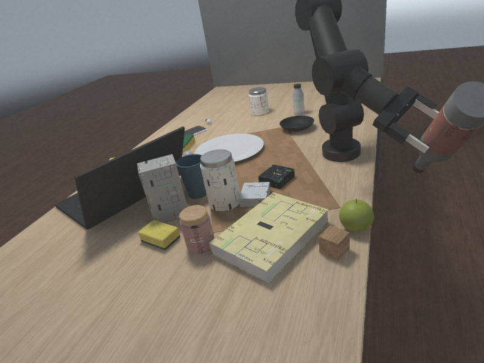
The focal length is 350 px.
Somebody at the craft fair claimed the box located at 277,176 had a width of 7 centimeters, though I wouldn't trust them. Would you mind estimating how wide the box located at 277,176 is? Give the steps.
Distance ≈ 102.8 cm
Edges: (262, 173), (290, 179)
Span in pixels = √((290 - 262)² + (179 - 173)²) = 29 px
True span = distance · span in pixels / focal length = 102.8 · 29 / 350 = 8.5 cm
